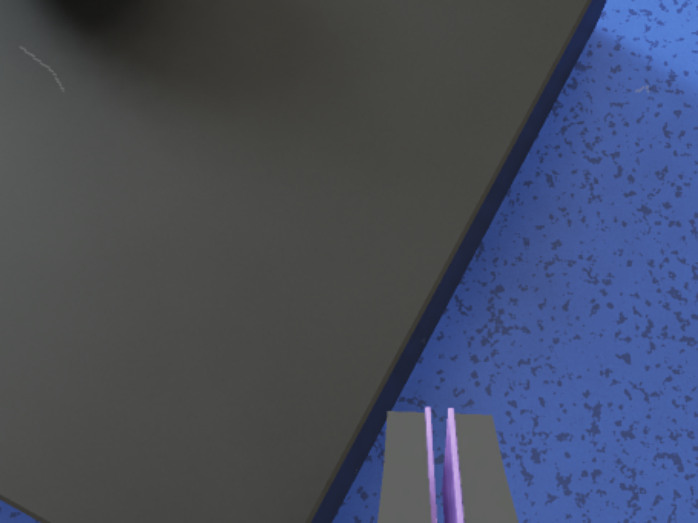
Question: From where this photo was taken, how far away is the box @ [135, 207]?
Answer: 20.1 cm

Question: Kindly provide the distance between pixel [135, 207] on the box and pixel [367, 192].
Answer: 4.4 cm

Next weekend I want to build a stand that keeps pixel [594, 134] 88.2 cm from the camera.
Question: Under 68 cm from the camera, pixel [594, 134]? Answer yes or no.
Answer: Yes

